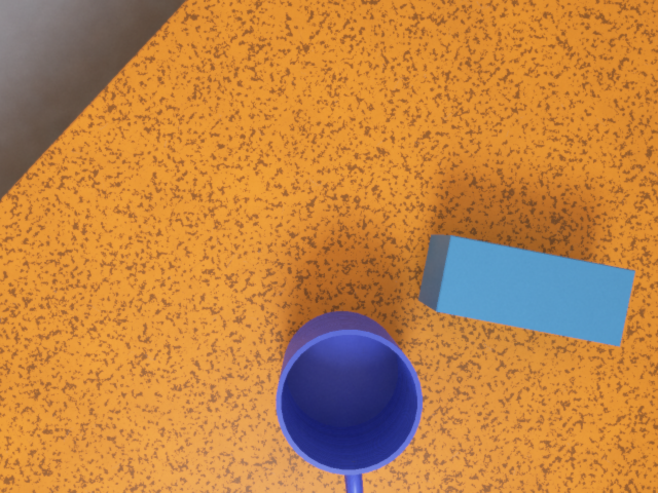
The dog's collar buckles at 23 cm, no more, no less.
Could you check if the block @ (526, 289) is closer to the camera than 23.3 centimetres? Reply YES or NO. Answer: NO
